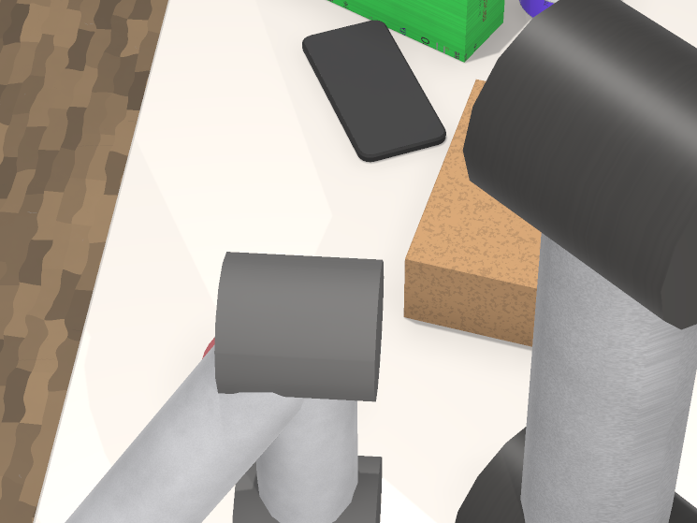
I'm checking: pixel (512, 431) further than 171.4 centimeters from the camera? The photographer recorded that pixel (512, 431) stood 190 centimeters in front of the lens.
yes
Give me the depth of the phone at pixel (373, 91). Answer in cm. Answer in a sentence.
That's 220.6 centimeters.
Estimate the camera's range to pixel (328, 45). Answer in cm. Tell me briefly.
Depth: 225.8 centimeters.
